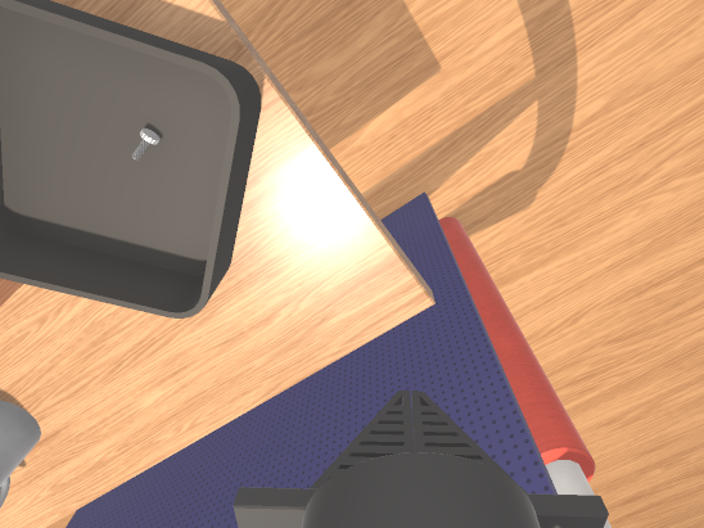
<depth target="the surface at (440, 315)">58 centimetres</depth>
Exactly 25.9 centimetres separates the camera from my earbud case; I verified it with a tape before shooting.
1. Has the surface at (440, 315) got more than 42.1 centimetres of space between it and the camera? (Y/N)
Y
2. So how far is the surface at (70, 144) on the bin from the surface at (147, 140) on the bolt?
6.3 centimetres
